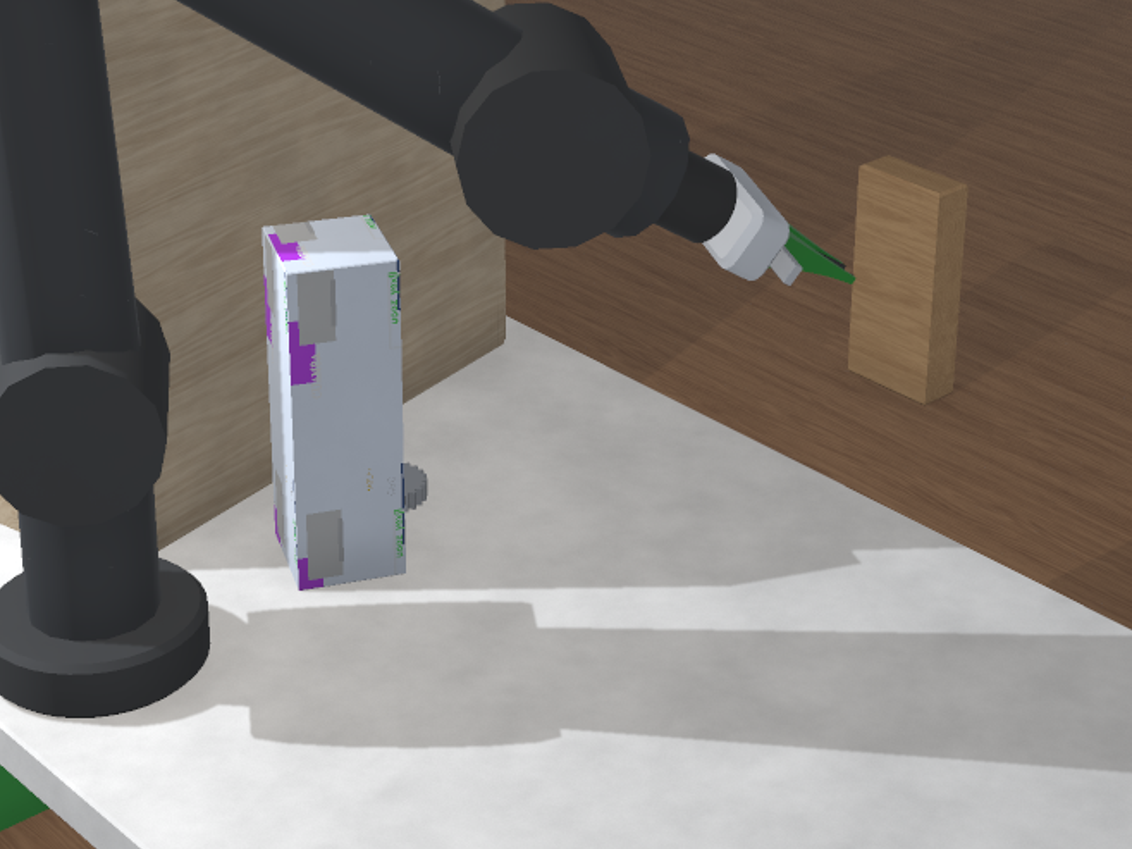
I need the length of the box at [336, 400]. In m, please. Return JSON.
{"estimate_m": 0.22}

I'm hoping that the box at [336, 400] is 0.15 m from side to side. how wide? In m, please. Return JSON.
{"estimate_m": 0.08}

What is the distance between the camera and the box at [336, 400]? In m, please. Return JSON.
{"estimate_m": 1.44}

